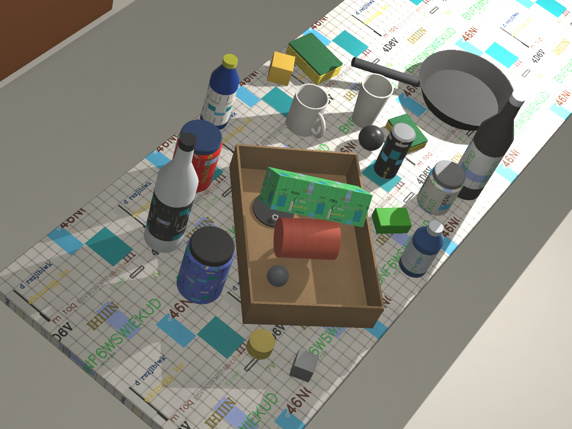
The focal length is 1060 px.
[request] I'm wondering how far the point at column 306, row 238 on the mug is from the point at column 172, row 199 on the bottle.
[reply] 0.28 metres.
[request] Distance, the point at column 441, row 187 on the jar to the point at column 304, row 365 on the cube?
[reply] 0.52 metres.
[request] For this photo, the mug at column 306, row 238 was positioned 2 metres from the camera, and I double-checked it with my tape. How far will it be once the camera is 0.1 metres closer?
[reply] 1.9 metres.
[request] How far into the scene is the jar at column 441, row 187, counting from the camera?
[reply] 2.17 metres.
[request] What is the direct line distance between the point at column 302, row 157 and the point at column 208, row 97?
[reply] 0.23 metres.
